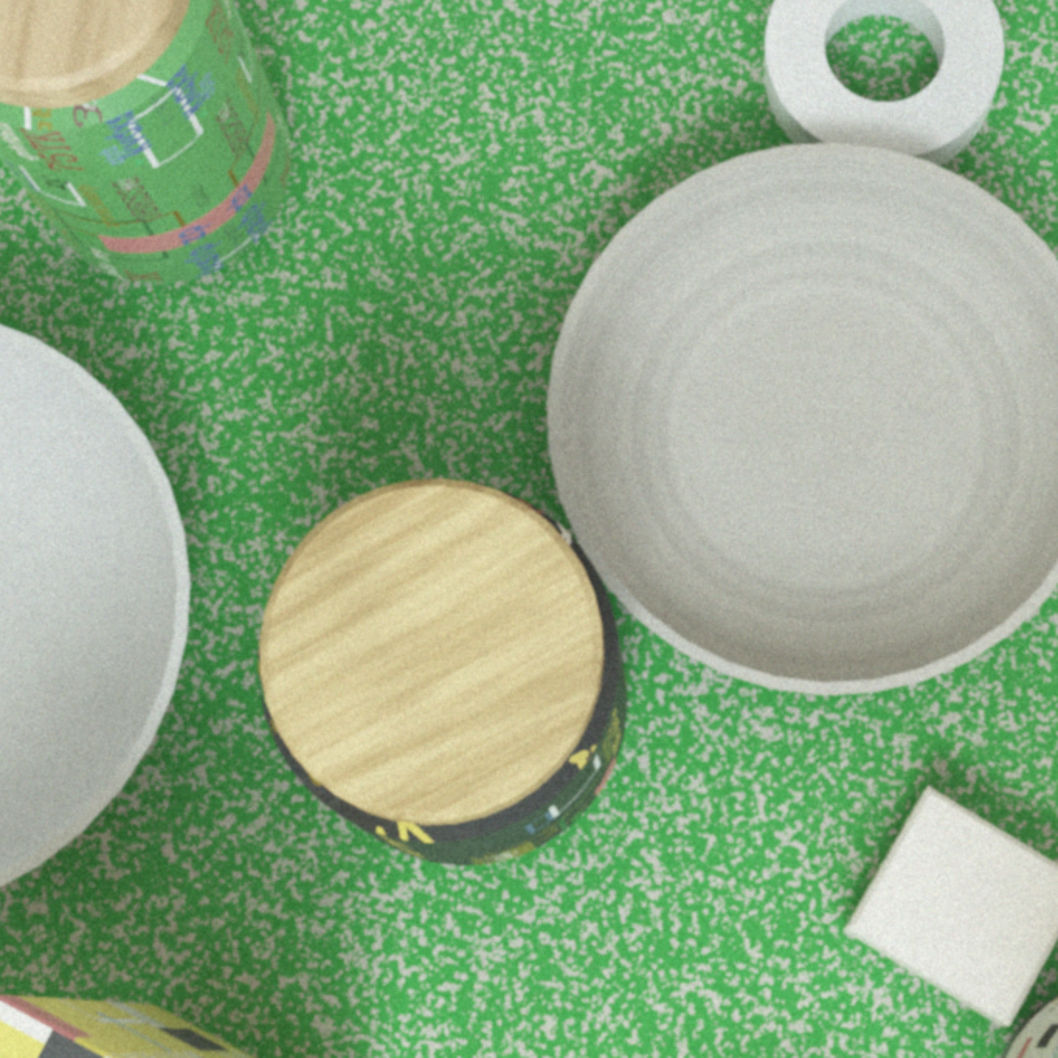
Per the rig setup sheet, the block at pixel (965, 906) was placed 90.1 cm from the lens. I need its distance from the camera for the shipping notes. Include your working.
Depth ≈ 90.1 cm (as stated)
Answer: 90.1 cm
